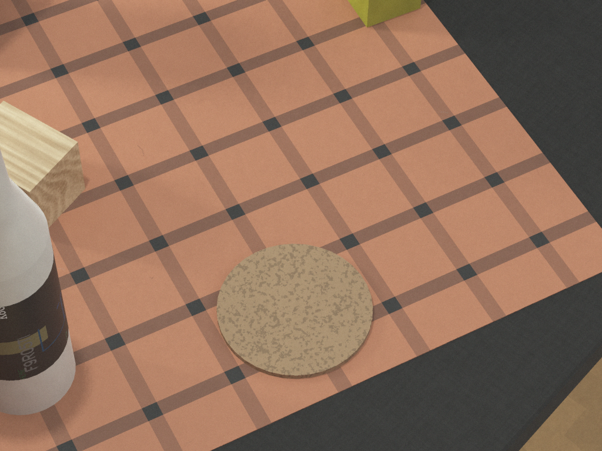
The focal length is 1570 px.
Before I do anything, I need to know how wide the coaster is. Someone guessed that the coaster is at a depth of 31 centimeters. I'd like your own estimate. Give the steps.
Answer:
Depth ≈ 94.7 cm
Edge pixels: (217, 311), (372, 311)
Span in the image = 372 - 217 = 155 px
Physical span = depth × span in the image / focal length = 94.7 × 155 / 1570 = 9.3 cm
